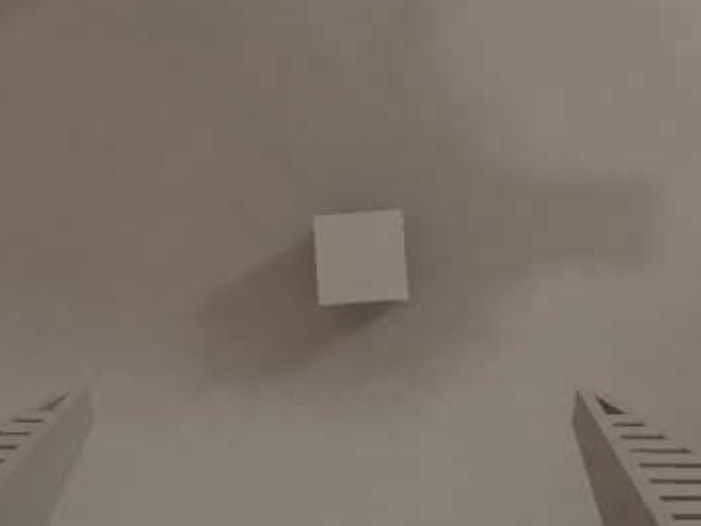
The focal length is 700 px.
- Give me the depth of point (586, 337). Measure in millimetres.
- roughly 267 mm
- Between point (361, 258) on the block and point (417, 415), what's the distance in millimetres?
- roughly 70 mm
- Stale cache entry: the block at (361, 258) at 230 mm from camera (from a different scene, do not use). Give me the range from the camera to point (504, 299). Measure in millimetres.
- roughly 271 mm
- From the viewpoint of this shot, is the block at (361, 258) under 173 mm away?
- no
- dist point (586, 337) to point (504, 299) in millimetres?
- roughly 34 mm
